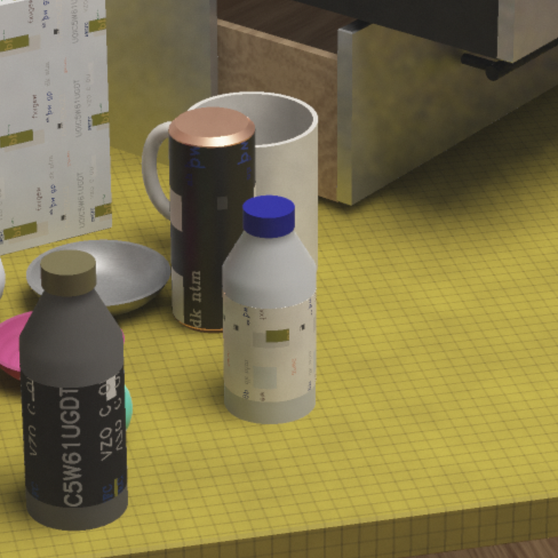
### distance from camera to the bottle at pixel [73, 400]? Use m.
1.6 metres

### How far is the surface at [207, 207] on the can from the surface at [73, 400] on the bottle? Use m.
0.23 metres

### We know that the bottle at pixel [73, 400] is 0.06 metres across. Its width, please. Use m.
0.06 metres

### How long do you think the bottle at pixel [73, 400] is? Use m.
0.17 metres

